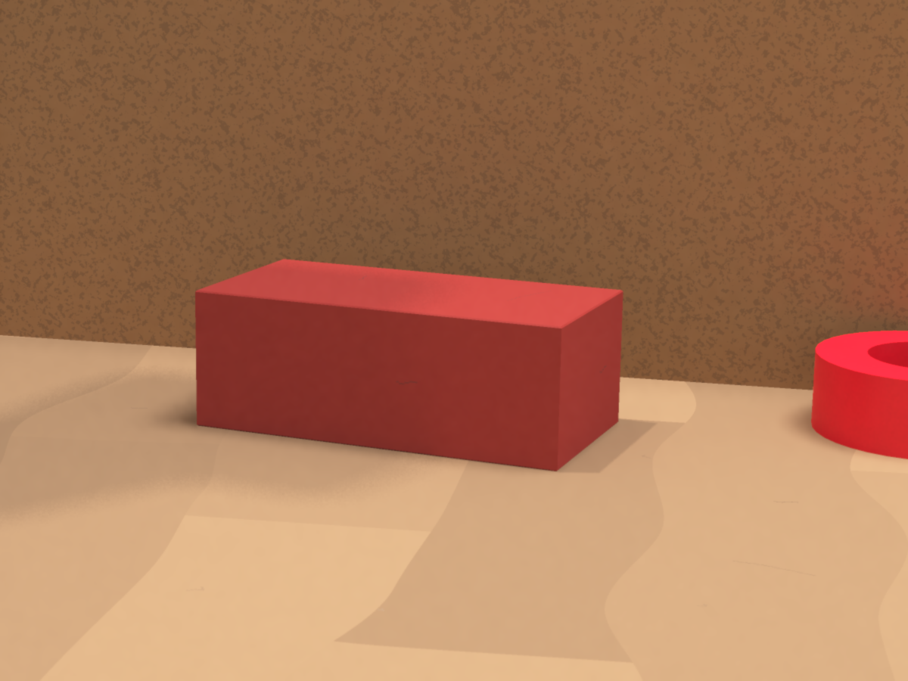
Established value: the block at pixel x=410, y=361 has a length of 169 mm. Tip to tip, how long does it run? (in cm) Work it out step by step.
Physical size ≈ 16.9 cm (given)
Answer: 16.9 cm
